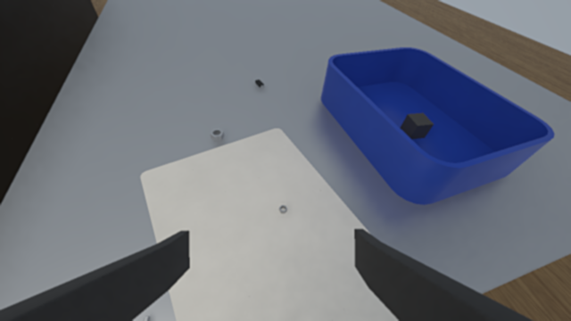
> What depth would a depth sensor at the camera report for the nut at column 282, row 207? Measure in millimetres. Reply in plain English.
I'd say 313 millimetres.
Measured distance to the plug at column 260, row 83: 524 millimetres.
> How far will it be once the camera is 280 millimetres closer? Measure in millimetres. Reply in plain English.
That would be 244 millimetres.
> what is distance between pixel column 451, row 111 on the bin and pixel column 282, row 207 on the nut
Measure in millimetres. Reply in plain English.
I get 416 millimetres.
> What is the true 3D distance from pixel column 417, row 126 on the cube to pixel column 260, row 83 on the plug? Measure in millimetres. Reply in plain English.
Straight line: 325 millimetres.
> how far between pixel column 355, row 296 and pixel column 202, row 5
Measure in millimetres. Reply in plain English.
Straight line: 1020 millimetres.
